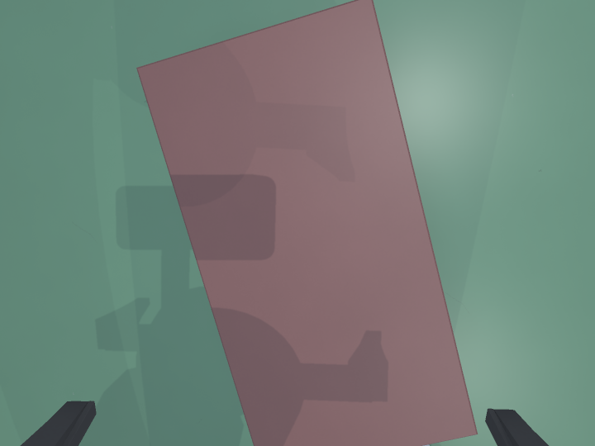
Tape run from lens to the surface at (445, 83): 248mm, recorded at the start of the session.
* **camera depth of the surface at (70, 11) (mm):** 255
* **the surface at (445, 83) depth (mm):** 248
